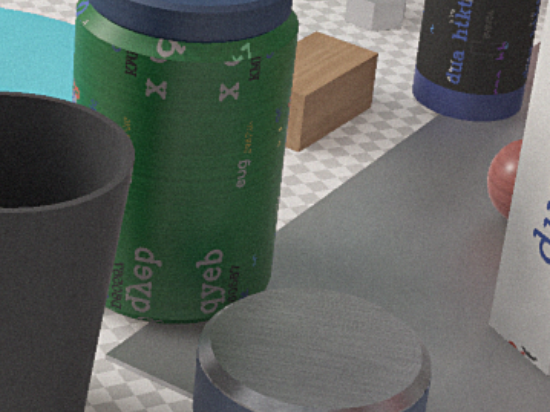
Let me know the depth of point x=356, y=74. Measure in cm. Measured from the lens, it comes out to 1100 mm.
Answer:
110 centimeters
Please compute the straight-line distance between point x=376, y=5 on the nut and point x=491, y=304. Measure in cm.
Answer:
35.2 centimeters
